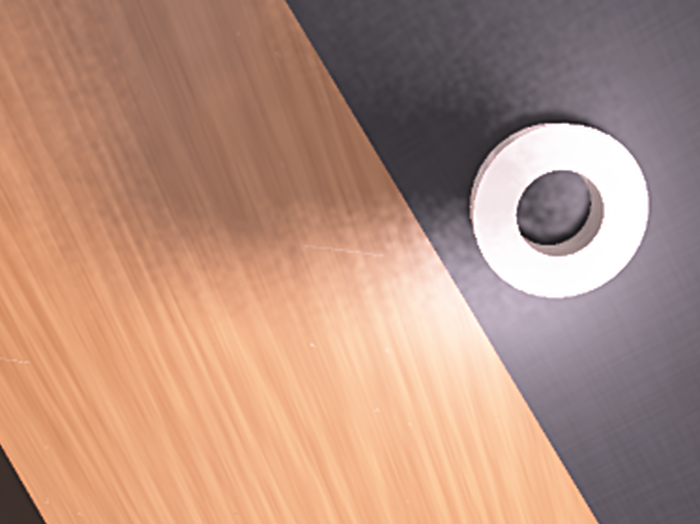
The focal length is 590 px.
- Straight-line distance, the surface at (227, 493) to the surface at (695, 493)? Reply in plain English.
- Going straight from the surface at (227, 493) to the surface at (695, 493) covers 212 millimetres.
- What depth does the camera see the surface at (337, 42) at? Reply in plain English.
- The camera sees the surface at (337, 42) at a depth of 218 millimetres.
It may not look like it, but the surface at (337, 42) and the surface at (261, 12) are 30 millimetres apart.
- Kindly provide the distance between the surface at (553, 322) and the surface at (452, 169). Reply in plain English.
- A straight line from the surface at (553, 322) to the surface at (452, 169) would be 78 millimetres long.
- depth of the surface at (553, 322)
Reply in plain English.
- The surface at (553, 322) is at a depth of 240 millimetres.
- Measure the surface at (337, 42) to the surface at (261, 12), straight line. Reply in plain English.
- Between the surface at (337, 42) and the surface at (261, 12), the distance is 30 millimetres.
